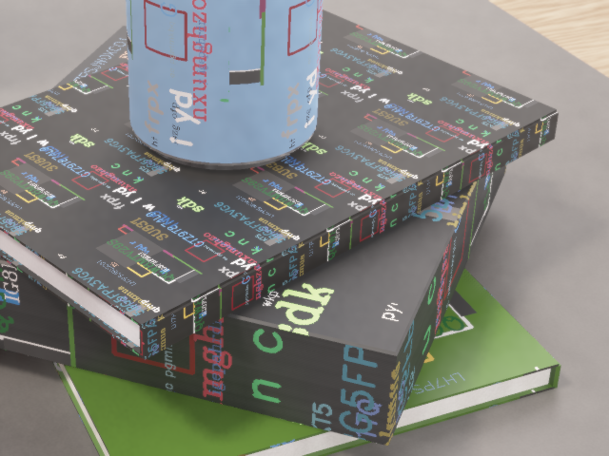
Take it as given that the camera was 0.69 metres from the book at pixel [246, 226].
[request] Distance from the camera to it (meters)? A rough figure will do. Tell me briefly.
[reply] That's given as 0.69 metres.
